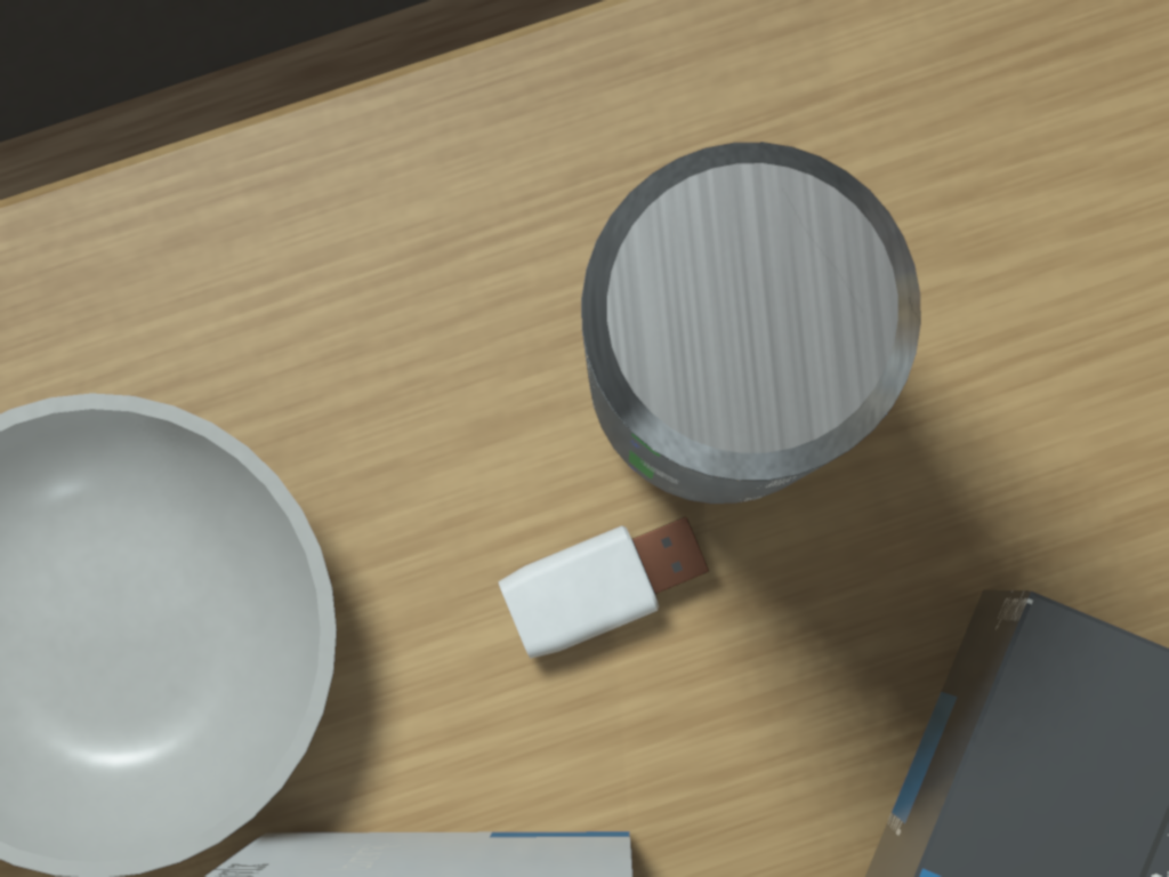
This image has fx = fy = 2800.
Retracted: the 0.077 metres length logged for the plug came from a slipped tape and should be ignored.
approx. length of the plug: 0.04 metres
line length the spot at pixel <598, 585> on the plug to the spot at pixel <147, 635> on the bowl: 0.091 metres
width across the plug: 0.018 metres
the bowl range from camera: 0.56 metres
